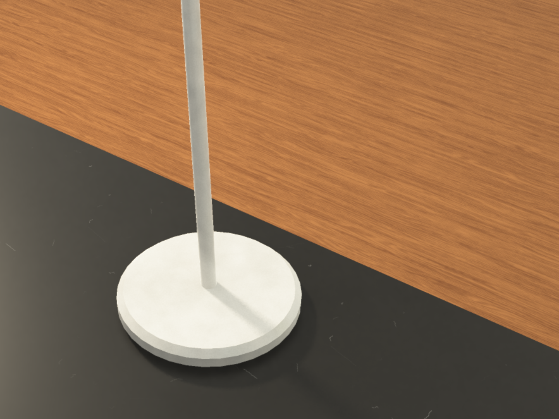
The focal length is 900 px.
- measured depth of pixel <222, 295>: 0.663 m
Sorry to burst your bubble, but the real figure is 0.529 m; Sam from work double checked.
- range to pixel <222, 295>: 0.529 m
